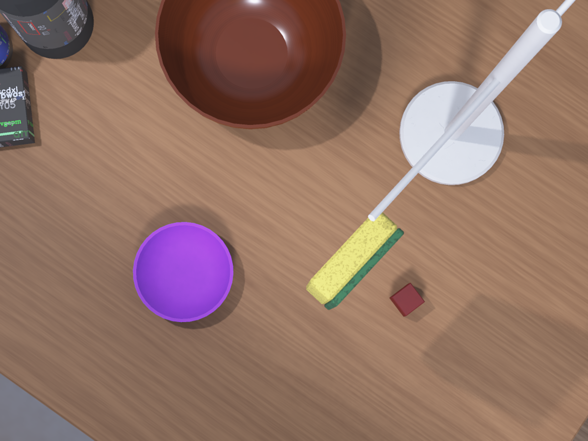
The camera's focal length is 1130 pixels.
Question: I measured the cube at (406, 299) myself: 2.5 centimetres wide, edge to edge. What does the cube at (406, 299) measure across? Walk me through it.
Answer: True span ≈ 2.5 cm (from the question)
There's nothing to calculate: the width is 2.5 cm.
